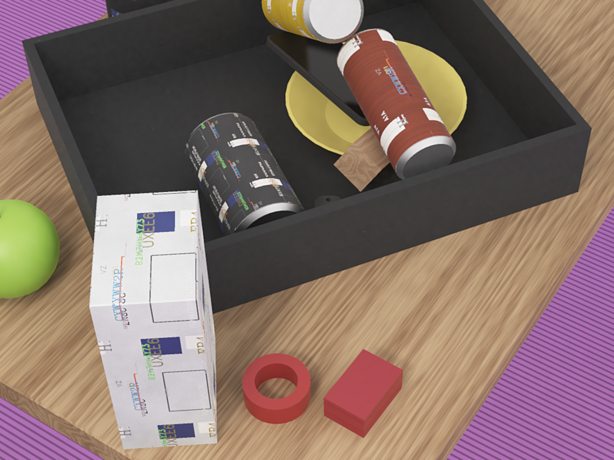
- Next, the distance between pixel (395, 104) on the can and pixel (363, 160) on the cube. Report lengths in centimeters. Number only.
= 5.4
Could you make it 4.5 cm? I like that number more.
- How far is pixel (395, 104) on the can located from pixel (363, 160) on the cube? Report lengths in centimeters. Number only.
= 5.4
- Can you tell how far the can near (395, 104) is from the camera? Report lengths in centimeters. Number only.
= 98.3
